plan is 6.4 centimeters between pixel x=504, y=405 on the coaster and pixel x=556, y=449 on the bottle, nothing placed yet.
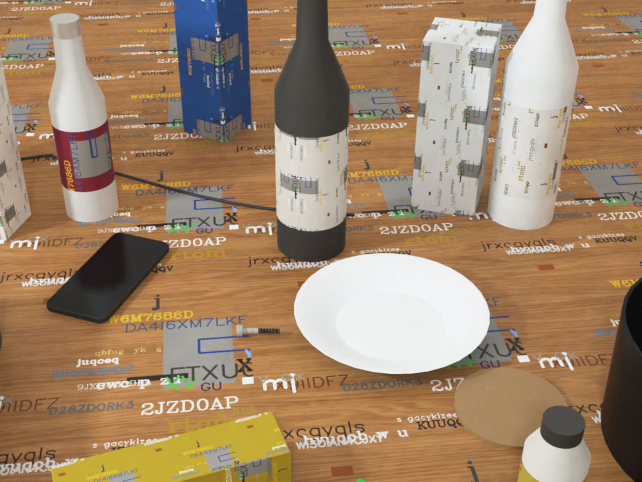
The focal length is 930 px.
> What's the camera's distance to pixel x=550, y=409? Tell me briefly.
67.4 centimeters, roughly.
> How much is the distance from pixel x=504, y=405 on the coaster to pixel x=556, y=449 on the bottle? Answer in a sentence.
They're about 15.9 centimeters apart.
